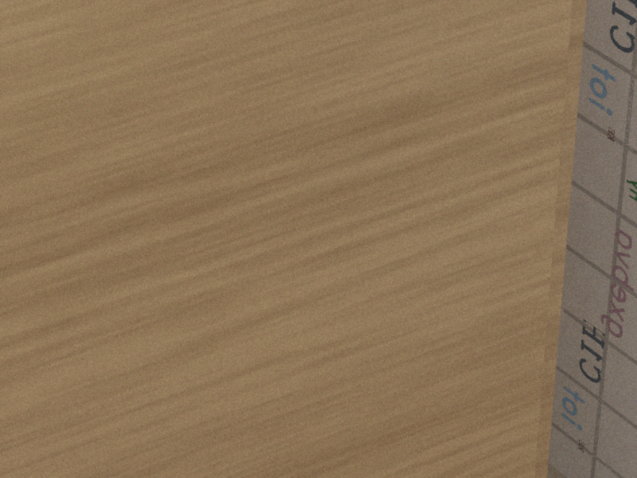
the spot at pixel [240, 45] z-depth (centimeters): 75.1
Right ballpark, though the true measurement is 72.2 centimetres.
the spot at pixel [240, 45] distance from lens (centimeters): 72.2
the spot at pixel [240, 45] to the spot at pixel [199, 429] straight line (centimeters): 16.3
